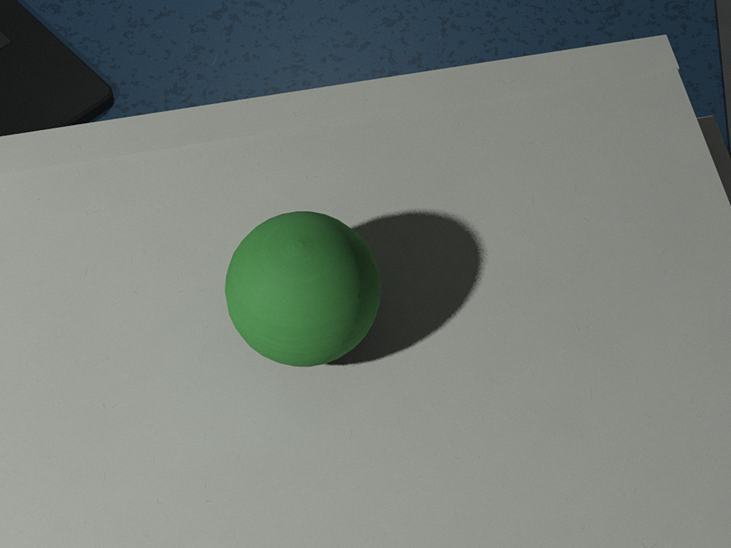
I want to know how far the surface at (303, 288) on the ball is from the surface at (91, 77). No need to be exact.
0.7 metres

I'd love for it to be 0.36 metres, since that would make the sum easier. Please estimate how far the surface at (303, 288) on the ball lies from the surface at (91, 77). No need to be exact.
0.7 metres

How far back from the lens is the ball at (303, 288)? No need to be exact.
0.36 metres

